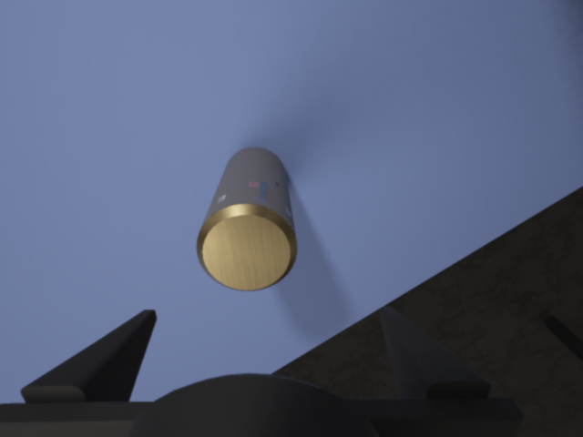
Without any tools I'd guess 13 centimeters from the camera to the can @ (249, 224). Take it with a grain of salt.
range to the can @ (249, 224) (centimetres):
17
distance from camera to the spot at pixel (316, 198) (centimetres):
31
